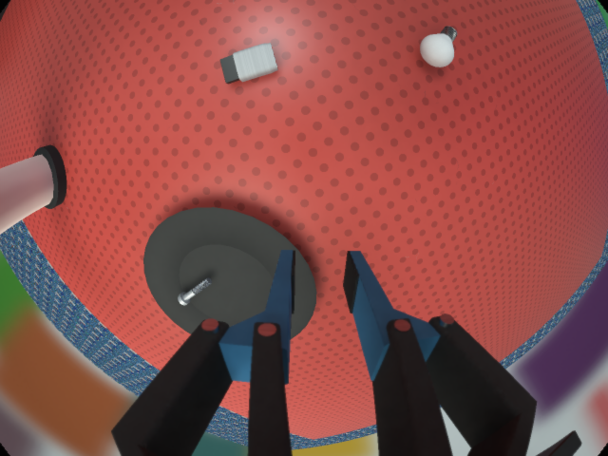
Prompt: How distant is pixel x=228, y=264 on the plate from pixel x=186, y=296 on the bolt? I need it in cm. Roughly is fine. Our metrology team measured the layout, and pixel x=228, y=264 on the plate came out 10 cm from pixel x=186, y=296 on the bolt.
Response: 10 cm

